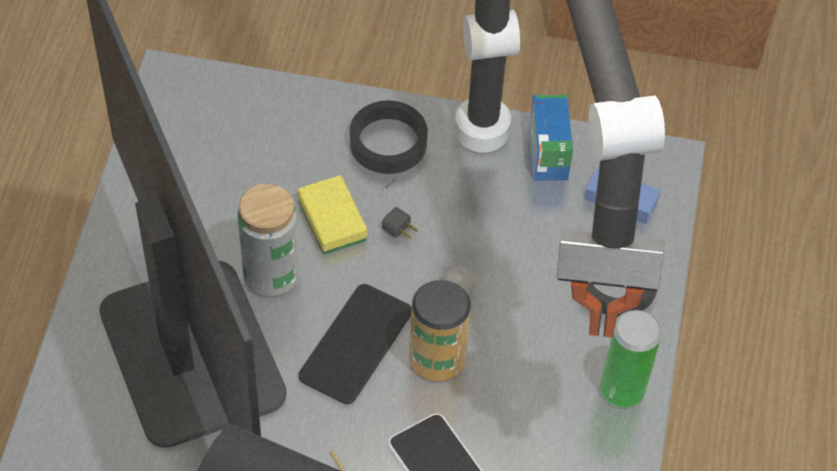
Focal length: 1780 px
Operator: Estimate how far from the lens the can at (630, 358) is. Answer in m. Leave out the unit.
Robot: 1.96
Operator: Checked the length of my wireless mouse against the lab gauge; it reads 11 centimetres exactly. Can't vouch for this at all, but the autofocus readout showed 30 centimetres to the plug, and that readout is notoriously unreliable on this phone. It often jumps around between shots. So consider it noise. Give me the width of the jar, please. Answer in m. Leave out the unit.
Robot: 0.06
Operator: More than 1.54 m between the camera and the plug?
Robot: Yes.
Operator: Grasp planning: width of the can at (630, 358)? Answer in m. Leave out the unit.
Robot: 0.05
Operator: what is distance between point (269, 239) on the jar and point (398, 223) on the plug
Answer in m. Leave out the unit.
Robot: 0.2
